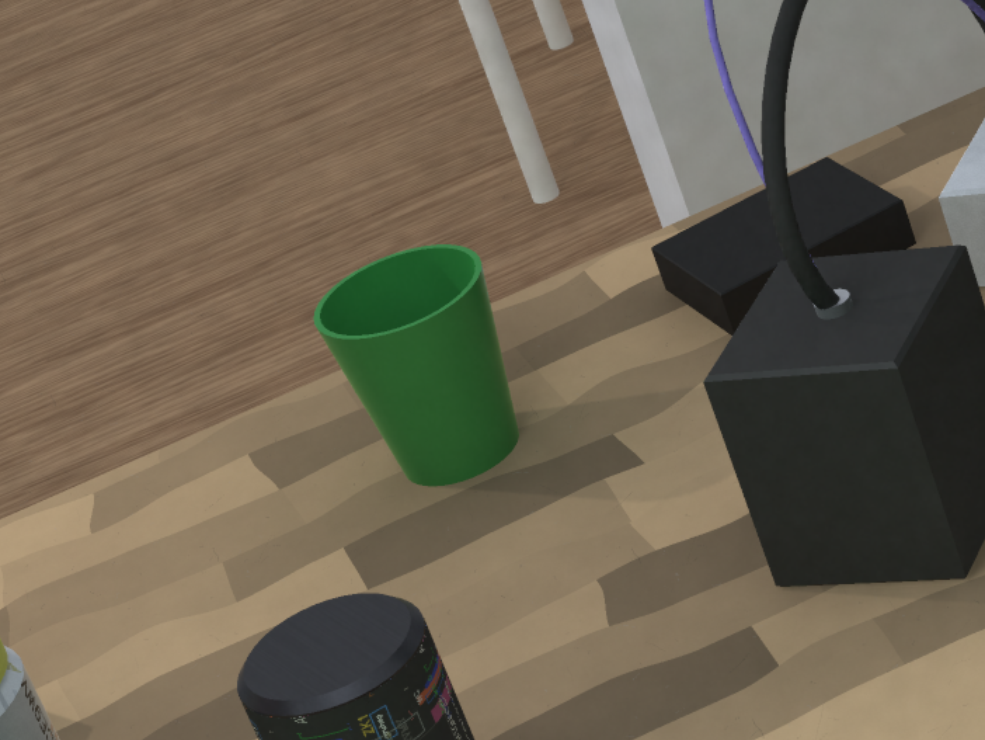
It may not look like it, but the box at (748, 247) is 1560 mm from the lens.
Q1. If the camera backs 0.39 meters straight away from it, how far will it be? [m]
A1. 1.95 meters

